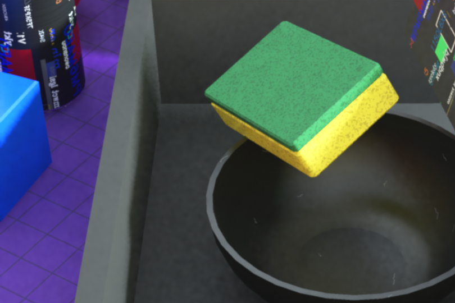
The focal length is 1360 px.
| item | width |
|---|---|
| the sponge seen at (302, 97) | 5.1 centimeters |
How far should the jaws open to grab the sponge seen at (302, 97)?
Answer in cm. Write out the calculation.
Physical size ≈ 5.1 cm (your figure)
No estimate is needed, so the answer is 5.1 cm.
